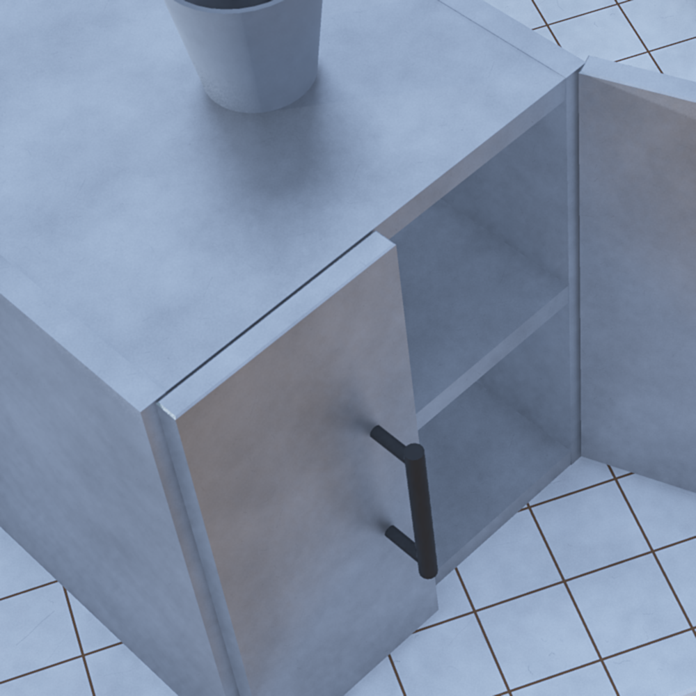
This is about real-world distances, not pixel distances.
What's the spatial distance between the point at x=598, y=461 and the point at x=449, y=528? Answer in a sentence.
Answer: I'd say 11.2 cm.
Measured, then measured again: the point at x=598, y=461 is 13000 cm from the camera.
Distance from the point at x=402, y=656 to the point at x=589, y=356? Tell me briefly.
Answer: roughly 21.5 cm
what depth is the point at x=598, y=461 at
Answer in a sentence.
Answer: That 13000 cm doesn't fit this picture. I'd estimate 127.2 cm.
